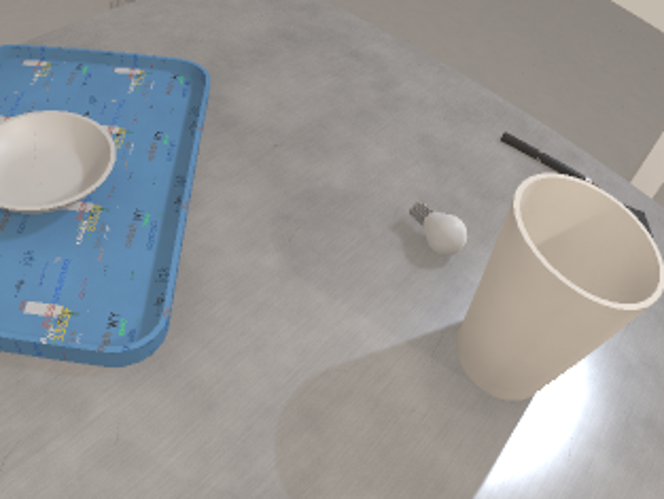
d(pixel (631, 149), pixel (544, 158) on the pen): 234.9 cm
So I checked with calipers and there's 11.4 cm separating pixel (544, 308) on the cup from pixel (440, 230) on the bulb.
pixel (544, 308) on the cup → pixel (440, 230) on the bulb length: 11.4 cm
